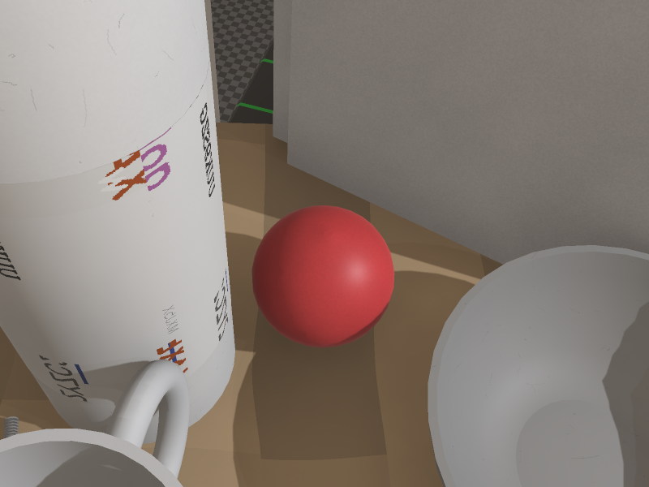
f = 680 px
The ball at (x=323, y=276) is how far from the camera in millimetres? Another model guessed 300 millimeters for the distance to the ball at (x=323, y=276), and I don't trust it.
242 millimetres.
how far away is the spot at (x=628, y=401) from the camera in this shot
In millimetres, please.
273 millimetres.
